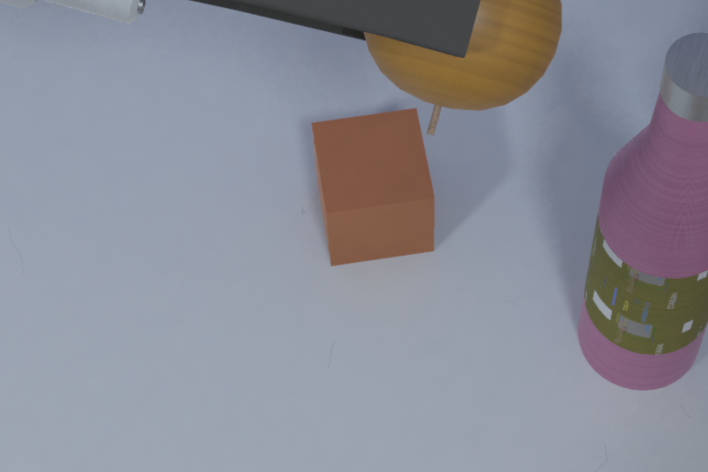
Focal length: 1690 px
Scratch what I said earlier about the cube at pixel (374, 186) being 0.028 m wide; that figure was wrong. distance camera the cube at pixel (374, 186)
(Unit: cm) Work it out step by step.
Real size ≈ 5.4 cm
Edges: (320, 194), (429, 178)
Size in the image = √((429 − 320)² + (194 − 178)²) = 110 px
Depth = focal length × real size / size in the image = 1690 × 5.4 / 110 = 83.0 cm
